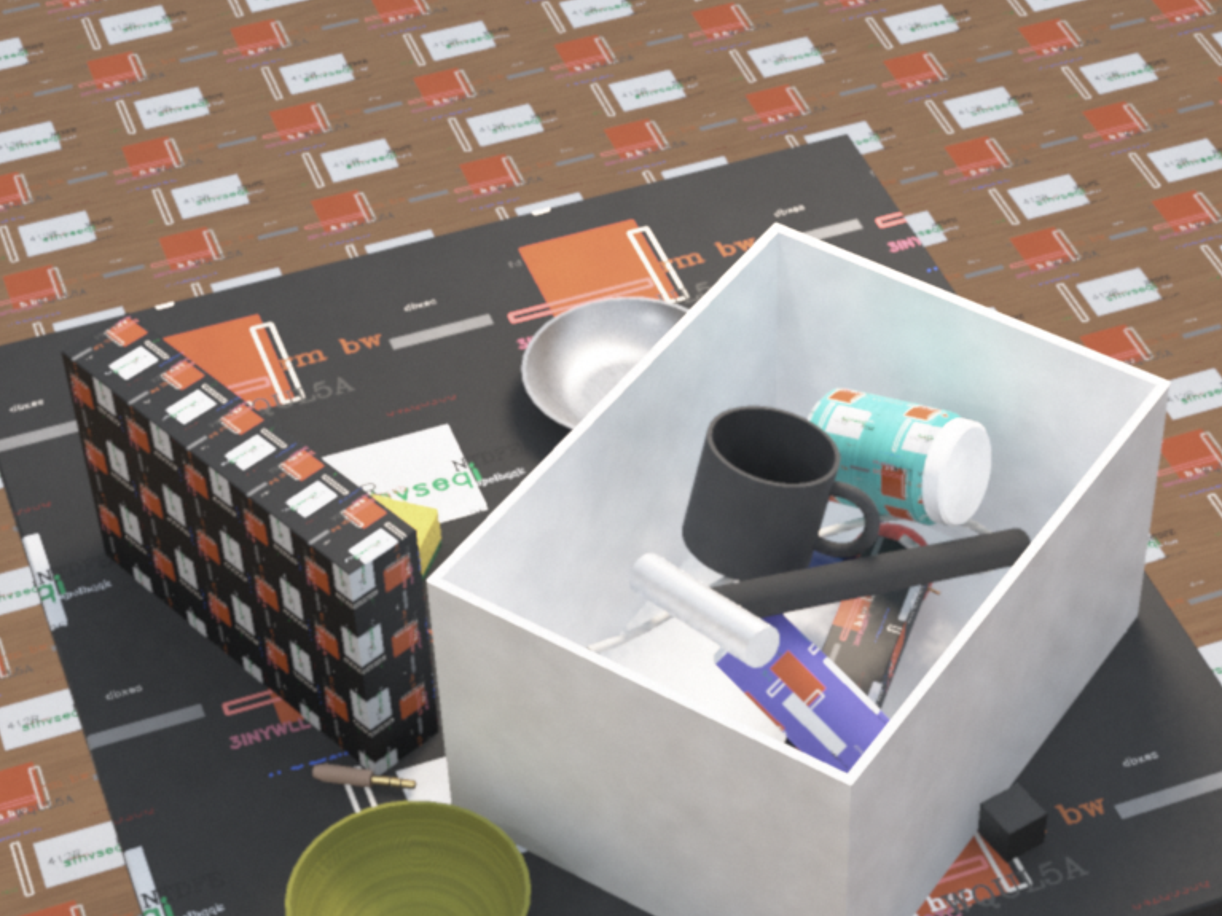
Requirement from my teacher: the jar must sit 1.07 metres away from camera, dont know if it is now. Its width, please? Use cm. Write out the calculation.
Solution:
Depth ≈ 197.7 cm
Endpoints: (836, 445), (987, 479)
Apparent span = √((987 − 836)² + (479 − 445)²) = 155 px
Focal length ≈ 3010 px
Physical span = depth × apparent span / focal length = 197.7 × 155 / 3010 = 10.2 cm
